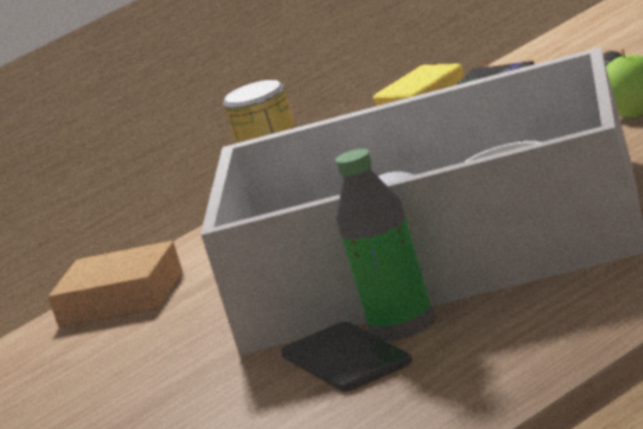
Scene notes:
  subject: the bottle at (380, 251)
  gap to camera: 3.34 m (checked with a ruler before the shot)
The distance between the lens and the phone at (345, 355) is 3.34 m.
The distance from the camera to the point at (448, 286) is 3.44 m.
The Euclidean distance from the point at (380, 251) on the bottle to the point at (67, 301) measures 0.58 m.
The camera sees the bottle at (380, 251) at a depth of 3.34 m.
